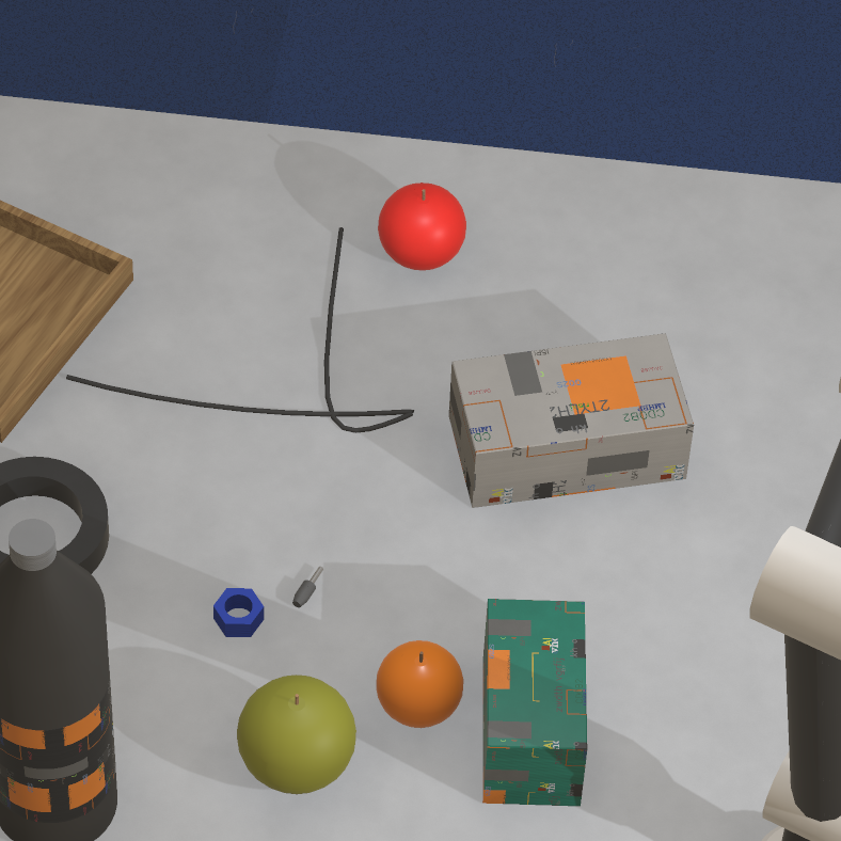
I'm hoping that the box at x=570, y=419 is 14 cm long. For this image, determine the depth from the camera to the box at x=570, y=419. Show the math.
Real size ≈ 17.5 cm
Edge pixels: (453, 435), (686, 404)
Size in the image = sqrt((686 - 453)^2 + (435 - 404)^2) = 235 px
Focal length ≈ 3610 px
Distance = focal length * real size / size in the image = 3610 * 17.5 / 235 = 268.8 cm
